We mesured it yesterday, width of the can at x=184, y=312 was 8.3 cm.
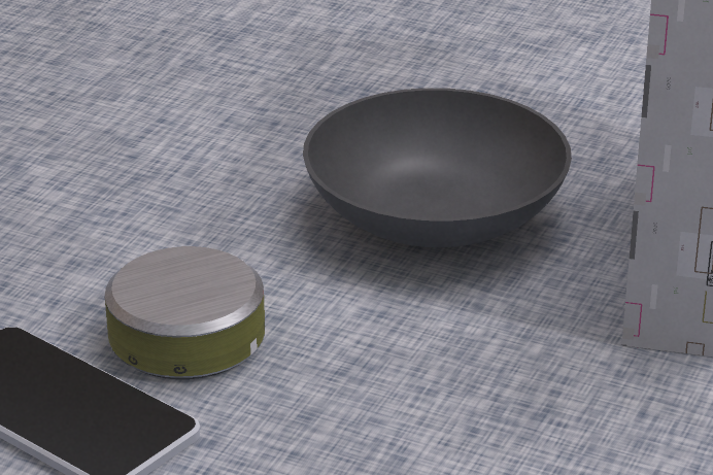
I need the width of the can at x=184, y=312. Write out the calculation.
Actual size = 8.3 cm (your figure)
There's nothing to calculate: the width is 8.3 cm.
